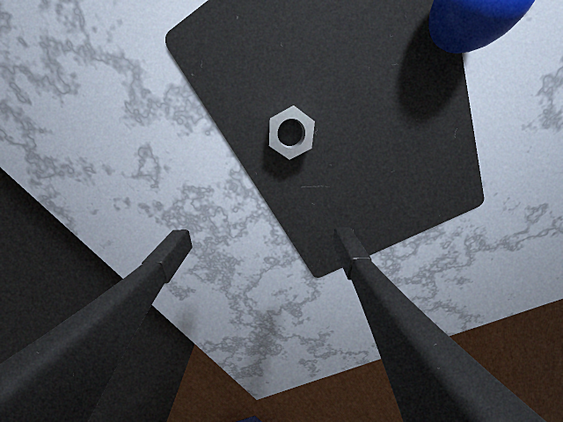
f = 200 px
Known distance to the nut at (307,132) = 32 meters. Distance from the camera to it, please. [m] It looks closer to 0.176 meters, so I'd double-check that 32 meters.
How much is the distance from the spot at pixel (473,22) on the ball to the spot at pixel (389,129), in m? Roughly 0.081 meters
